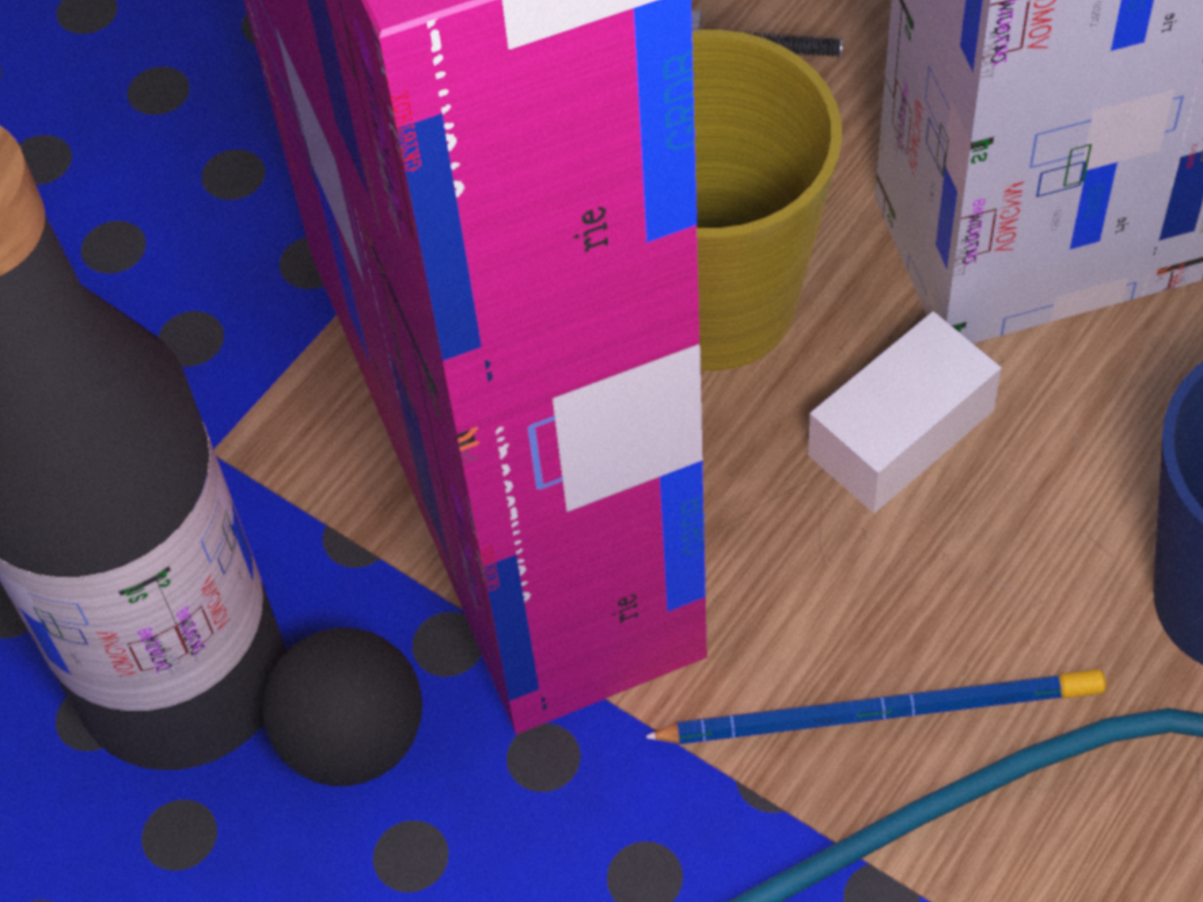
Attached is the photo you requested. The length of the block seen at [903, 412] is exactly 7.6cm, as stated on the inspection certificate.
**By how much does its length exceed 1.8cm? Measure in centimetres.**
5.8

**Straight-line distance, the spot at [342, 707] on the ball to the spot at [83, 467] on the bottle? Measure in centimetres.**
16

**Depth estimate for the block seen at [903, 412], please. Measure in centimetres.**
91.1

